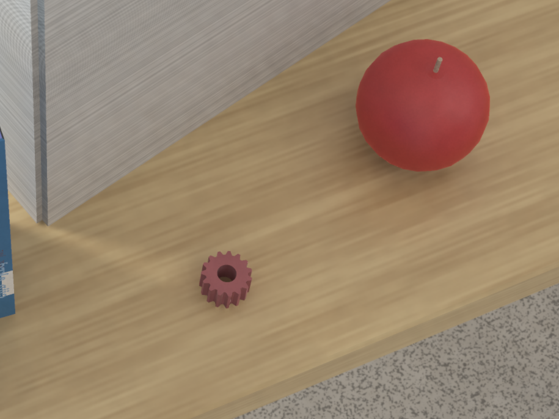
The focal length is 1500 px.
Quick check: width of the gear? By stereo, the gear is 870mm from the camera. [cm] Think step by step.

Depth: about 87.0 cm (from the question)
Endpoints: (201, 273), (250, 285)
Size in the image = sqrt((250 - 201)^2 + (285 - 273)^2) = 50 px
Physical size = depth * size in the image / focal length = 87.0 * 50 / 1500 = 2.9 cm
